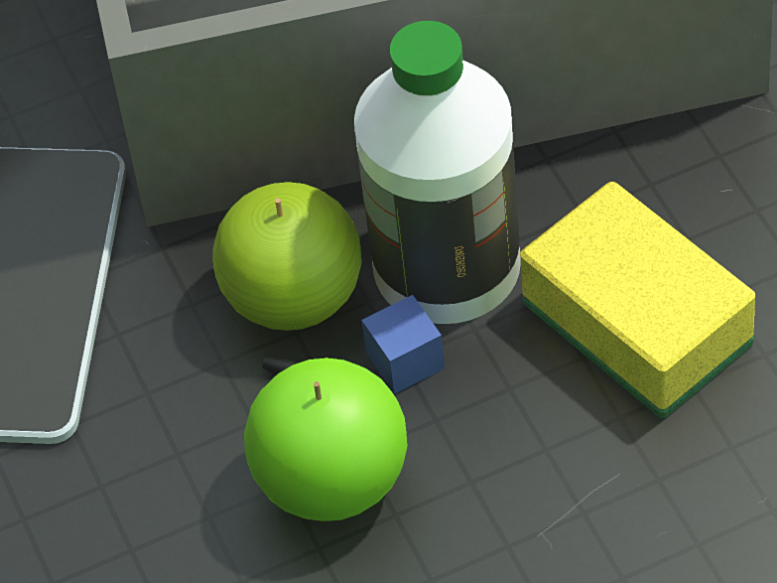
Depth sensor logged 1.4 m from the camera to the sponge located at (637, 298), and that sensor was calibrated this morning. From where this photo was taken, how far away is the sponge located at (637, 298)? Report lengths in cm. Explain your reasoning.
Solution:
Depth = 140.0 cm, as given
No estimate is needed, so the answer is 140.0 cm.
